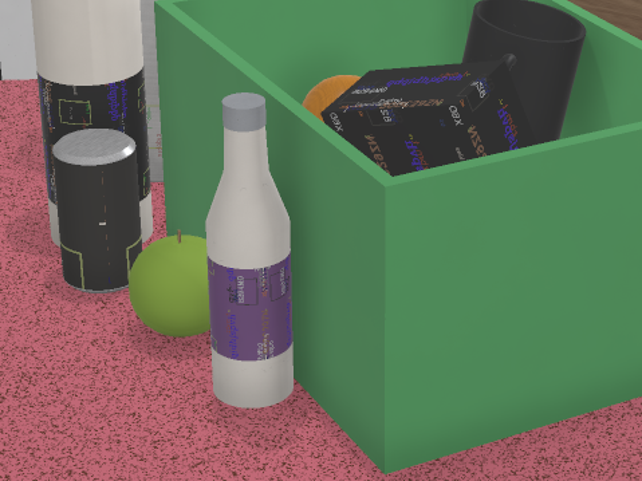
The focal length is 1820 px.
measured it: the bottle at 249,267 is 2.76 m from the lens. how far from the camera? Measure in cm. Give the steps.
Depth = 276.0 cm (given)
There's nothing to calculate: the depth is 276.0 cm.
